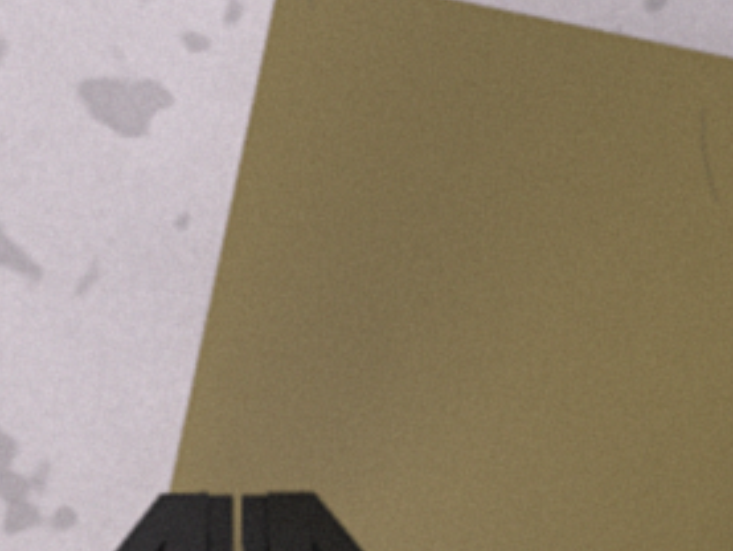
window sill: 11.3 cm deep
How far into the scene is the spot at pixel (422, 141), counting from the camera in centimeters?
11.9 centimeters
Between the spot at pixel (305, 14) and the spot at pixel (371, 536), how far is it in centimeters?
5 centimeters
